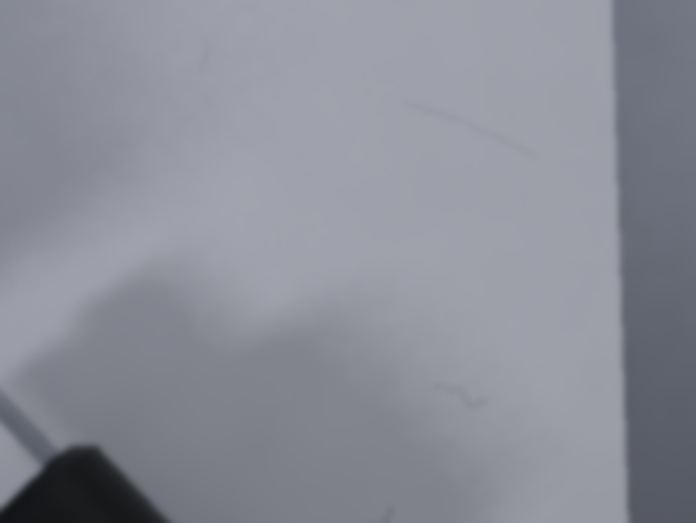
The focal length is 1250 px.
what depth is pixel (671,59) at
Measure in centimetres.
18.3 centimeters
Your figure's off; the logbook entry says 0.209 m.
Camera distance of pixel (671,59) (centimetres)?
20.9 centimeters
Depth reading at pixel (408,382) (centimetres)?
20.6 centimeters
